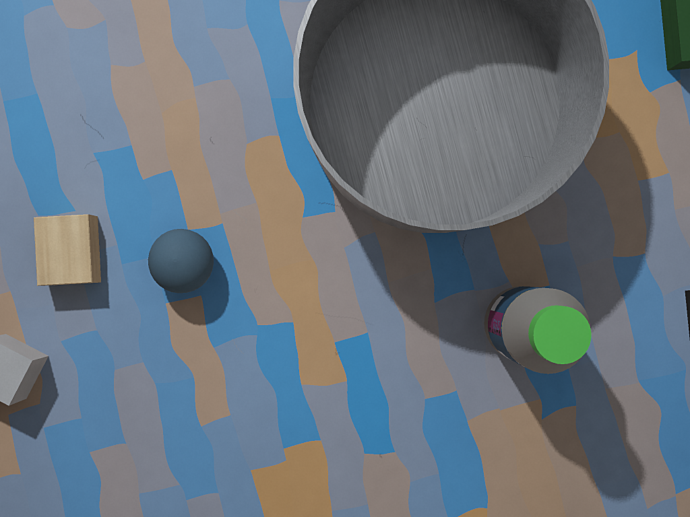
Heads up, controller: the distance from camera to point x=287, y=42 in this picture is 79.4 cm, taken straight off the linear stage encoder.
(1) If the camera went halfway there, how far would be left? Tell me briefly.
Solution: That comes to 39.7 cm.
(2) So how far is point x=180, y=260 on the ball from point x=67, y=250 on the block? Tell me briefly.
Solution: 10.2 cm
